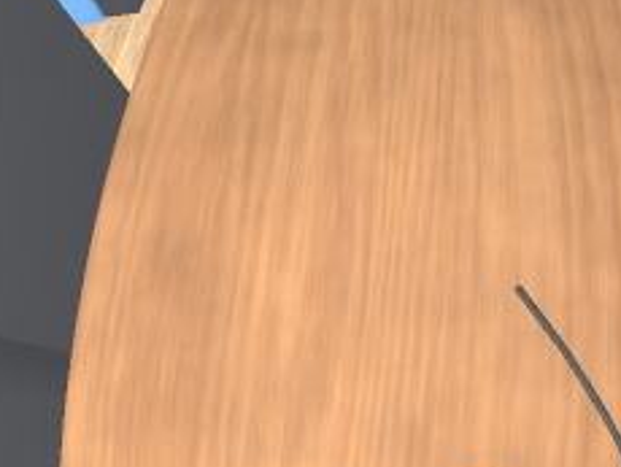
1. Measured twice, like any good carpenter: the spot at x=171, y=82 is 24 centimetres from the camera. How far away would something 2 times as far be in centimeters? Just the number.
48
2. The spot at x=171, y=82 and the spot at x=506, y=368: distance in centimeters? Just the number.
20
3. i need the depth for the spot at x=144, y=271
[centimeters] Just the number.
21
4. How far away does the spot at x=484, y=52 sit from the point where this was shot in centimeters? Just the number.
22
